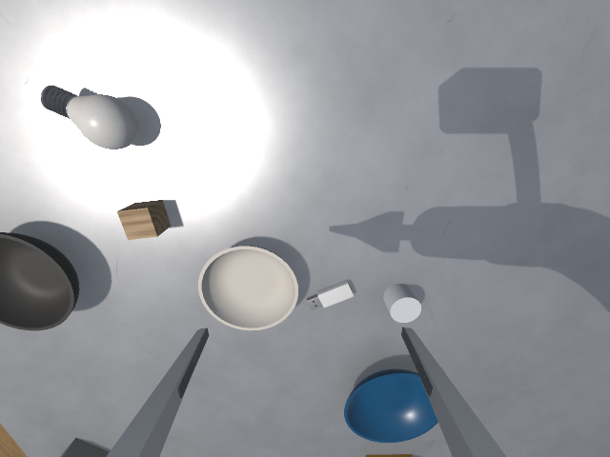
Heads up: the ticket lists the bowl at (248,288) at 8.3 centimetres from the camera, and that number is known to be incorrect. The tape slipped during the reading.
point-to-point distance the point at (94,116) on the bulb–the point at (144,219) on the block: 7.4 centimetres
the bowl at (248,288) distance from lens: 25.3 centimetres
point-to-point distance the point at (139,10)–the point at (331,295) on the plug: 25.7 centimetres
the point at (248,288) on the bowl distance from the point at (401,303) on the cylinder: 14 centimetres
